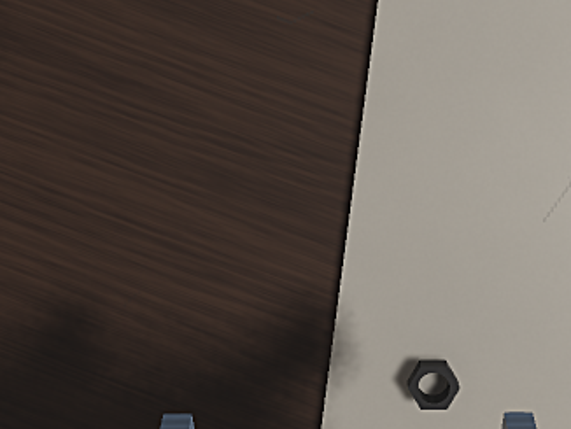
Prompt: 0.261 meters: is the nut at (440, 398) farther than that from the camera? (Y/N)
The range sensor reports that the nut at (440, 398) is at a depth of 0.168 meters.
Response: N

